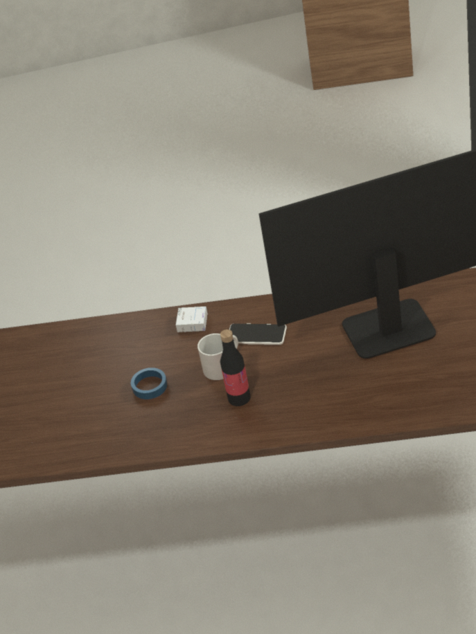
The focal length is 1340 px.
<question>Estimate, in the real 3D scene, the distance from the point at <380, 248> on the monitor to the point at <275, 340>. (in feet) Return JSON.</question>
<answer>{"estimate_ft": 1.4}</answer>
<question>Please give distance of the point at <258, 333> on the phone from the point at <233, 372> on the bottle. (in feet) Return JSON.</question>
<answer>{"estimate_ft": 0.9}</answer>
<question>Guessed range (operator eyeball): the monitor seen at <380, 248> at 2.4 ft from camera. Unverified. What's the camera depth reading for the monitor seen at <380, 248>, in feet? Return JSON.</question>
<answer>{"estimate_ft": 11.2}</answer>
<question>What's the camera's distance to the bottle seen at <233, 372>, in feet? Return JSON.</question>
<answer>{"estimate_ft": 11.1}</answer>
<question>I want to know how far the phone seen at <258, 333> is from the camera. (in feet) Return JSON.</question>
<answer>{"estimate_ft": 12}</answer>
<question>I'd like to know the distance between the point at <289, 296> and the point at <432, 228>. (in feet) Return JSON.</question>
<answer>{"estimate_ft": 1.3}</answer>
